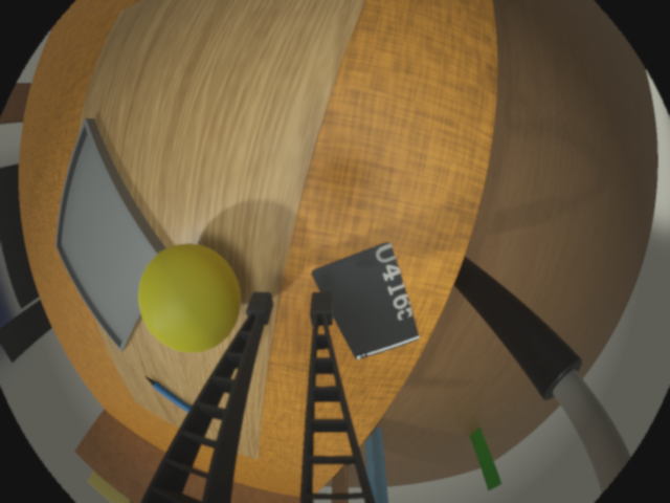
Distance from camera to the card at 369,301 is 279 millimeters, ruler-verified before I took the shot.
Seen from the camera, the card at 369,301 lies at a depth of 279 millimeters.
